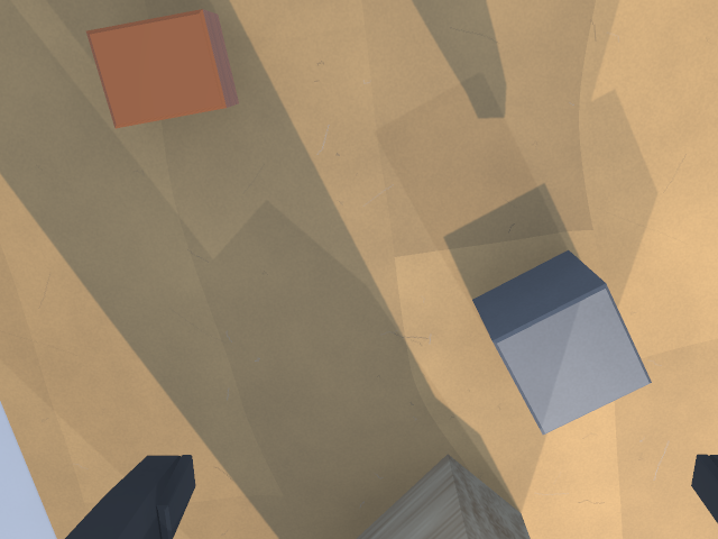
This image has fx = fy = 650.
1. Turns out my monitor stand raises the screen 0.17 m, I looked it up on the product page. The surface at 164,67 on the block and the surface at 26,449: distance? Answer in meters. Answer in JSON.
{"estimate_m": 0.132}
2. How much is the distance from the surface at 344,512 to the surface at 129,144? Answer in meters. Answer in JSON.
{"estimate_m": 0.135}
